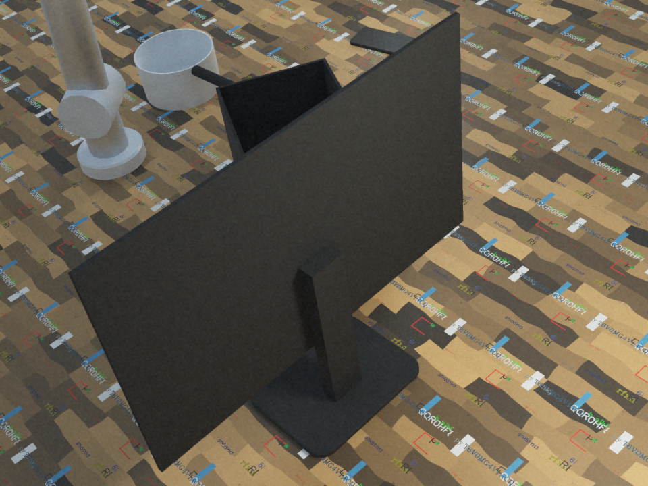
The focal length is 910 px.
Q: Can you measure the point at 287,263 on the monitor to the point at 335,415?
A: approximately 292 millimeters
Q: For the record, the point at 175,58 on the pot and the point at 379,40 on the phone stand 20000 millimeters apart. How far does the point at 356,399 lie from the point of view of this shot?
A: approximately 1333 millimeters
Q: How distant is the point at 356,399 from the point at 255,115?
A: approximately 575 millimeters
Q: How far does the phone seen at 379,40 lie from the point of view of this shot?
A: approximately 2009 millimeters
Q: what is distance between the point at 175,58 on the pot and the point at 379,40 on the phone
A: 20000 millimeters can't be right. It looks like about 454 millimeters.
